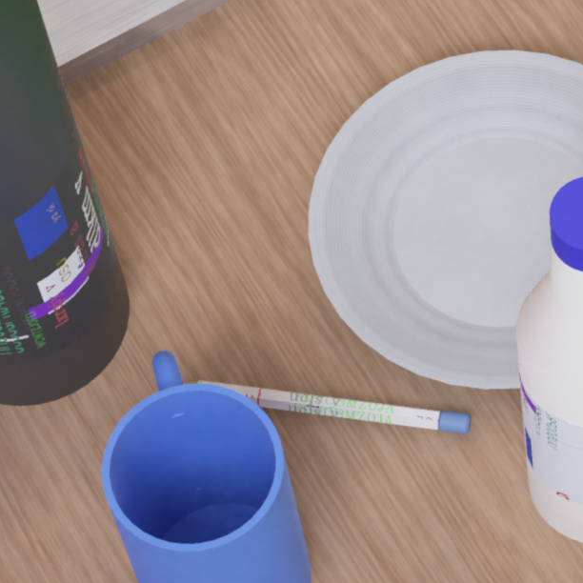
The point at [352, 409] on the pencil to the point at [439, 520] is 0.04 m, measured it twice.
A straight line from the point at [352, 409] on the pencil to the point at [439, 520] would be 0.04 m long.
